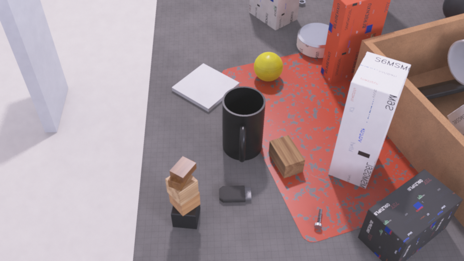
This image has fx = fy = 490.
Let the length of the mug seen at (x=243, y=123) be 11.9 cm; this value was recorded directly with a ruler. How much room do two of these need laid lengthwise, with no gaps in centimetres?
23.8 cm
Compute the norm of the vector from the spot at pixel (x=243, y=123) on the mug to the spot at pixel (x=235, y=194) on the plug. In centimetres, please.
around 10.8 cm
